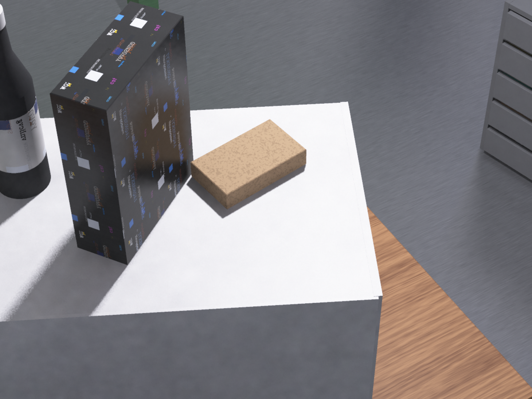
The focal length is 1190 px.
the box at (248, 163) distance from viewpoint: 1.29m.
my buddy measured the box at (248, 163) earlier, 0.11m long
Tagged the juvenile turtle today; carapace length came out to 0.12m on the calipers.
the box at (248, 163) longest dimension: 0.11m.
